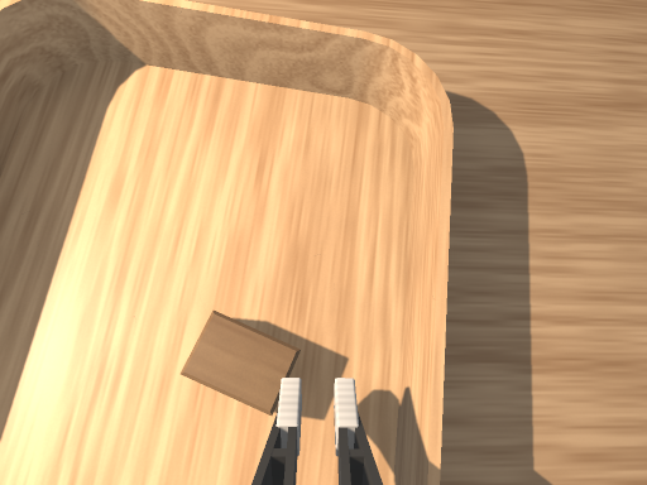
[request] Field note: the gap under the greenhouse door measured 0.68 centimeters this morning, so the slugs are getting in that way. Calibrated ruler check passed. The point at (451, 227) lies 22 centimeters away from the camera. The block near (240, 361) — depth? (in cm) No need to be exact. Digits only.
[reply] 17
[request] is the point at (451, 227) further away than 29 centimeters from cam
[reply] no
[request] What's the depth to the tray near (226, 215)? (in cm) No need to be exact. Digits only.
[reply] 21
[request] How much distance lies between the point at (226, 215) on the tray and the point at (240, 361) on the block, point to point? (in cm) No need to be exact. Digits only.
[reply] 7
